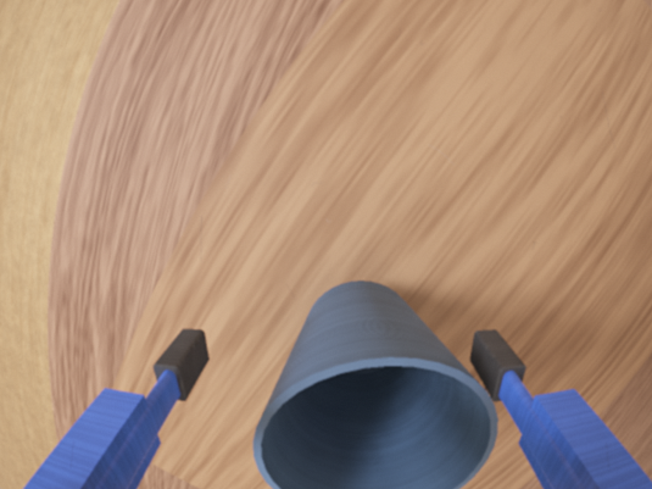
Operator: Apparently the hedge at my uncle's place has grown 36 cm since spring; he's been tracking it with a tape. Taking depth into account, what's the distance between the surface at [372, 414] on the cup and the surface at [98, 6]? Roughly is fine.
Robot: ~145 cm
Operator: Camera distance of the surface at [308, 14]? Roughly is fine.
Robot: ~16 cm
